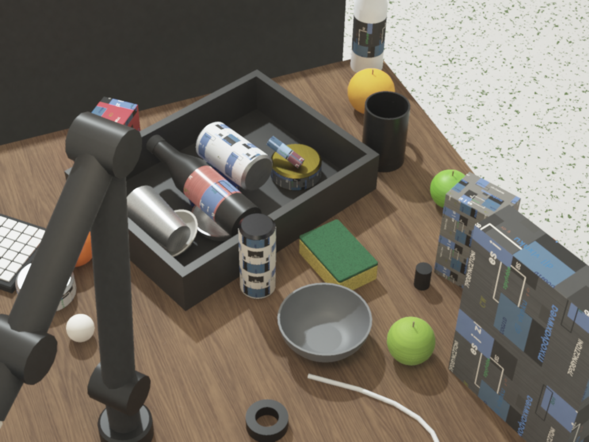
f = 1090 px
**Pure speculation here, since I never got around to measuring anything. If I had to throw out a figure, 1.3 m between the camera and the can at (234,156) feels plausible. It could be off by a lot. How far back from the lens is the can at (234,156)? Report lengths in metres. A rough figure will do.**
I'd say 1.7 m.

